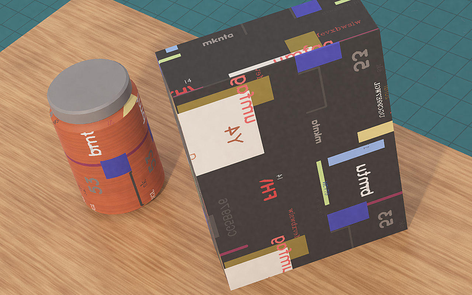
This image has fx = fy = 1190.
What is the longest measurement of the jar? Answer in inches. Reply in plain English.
It comes to about 5.6 inches.

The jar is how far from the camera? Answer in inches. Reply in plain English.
I'd say 40.2 inches.

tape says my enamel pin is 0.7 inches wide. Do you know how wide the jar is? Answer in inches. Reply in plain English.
3.1 inches, roughly.

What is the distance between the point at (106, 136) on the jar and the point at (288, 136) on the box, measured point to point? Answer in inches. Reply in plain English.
7.4 inches or so.

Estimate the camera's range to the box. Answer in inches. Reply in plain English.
35.7 inches, roughly.

